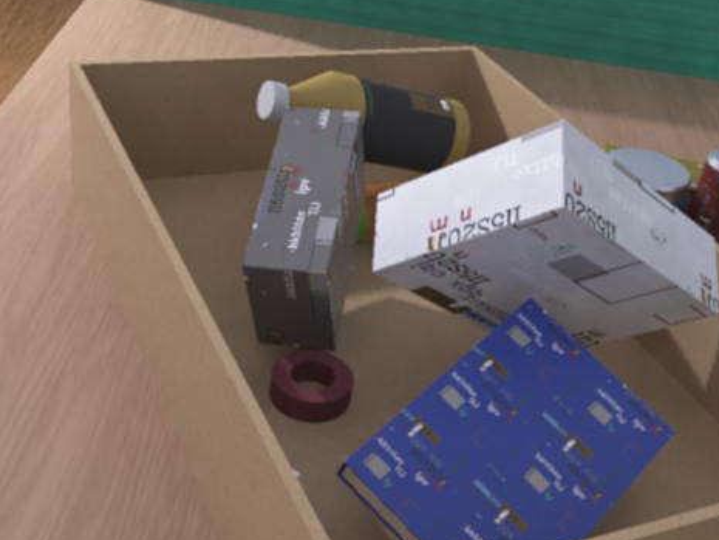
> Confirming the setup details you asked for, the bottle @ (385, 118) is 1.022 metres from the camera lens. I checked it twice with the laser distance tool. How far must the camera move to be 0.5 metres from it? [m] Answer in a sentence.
Going by the figure you gave, it's 0.522 metres.
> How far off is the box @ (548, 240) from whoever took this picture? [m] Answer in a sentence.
The distance from the camera to the box @ (548, 240) is 0.773 metres.
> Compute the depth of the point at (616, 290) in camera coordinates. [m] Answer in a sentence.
The point at (616, 290) sits 0.842 metres from the camera.
